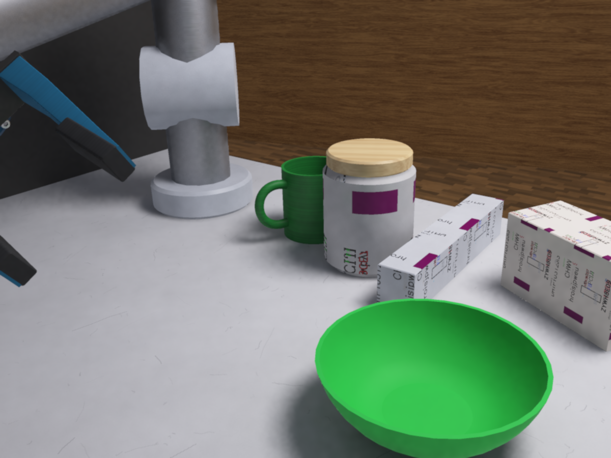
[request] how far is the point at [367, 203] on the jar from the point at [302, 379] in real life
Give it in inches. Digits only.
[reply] 7.1
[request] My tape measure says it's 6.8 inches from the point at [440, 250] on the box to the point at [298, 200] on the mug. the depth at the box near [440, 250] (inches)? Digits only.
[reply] 21.8
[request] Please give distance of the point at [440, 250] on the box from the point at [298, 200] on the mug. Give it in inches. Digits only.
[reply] 6.8
